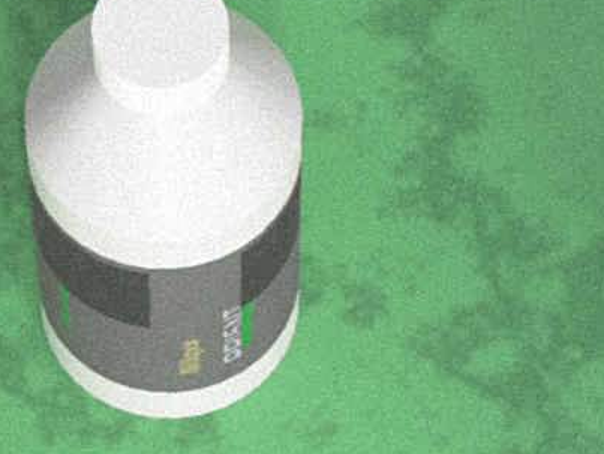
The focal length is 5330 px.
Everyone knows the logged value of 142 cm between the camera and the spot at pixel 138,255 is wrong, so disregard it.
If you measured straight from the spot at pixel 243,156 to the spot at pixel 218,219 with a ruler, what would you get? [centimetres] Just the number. 1.5
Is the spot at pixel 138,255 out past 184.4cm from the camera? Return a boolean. False
